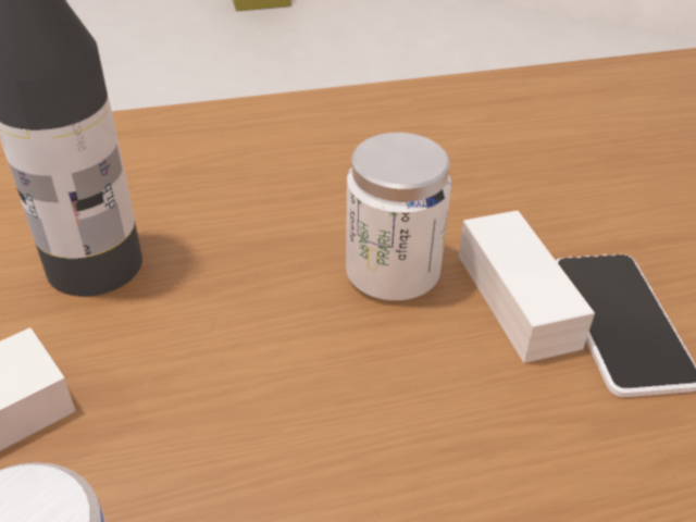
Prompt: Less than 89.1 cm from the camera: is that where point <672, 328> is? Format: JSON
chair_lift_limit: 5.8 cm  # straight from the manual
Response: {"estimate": true}

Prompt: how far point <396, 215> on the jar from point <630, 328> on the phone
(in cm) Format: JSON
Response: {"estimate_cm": 19.7}

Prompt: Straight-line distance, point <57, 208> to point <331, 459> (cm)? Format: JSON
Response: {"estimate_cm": 25.8}

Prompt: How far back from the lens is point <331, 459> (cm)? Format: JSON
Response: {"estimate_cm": 49.4}

